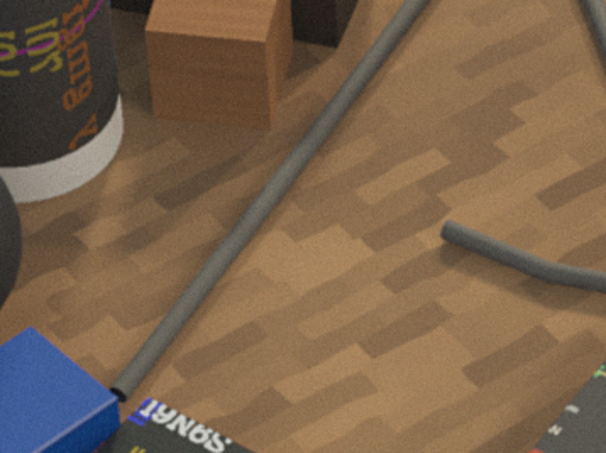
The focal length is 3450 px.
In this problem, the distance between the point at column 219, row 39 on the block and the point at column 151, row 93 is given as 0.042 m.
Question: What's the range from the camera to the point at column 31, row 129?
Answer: approximately 0.944 m

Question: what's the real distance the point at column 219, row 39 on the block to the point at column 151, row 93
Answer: 0.042 m

